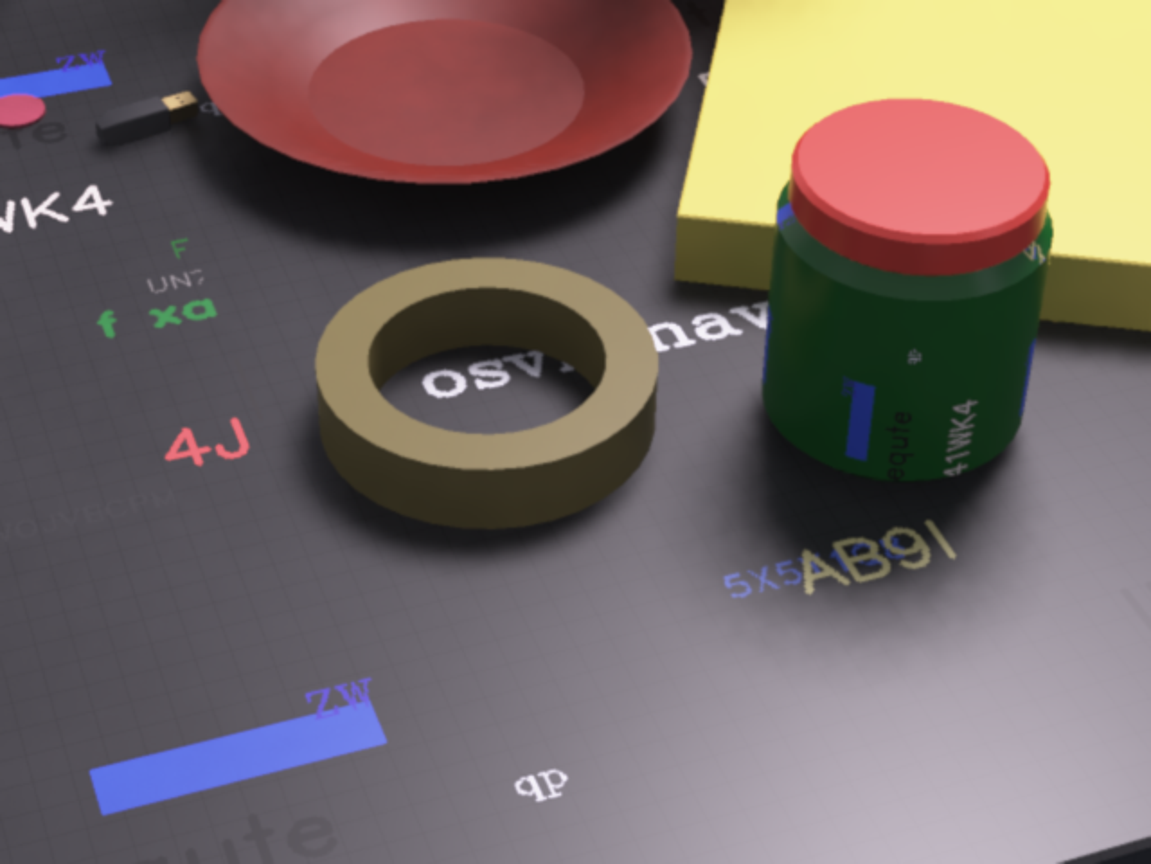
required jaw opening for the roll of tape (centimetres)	10.5
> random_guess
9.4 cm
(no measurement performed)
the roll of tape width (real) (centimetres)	10.5
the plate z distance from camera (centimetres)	94.5
